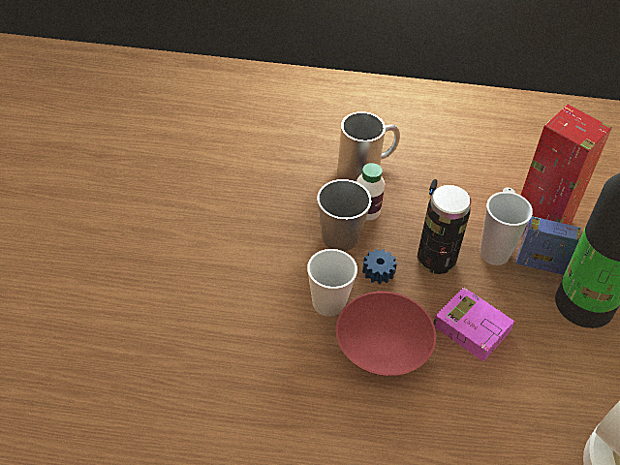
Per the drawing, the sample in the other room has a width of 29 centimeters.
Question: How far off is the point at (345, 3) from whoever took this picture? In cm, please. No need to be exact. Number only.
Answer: 157

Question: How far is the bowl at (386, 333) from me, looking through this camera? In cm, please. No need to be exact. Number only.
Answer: 118

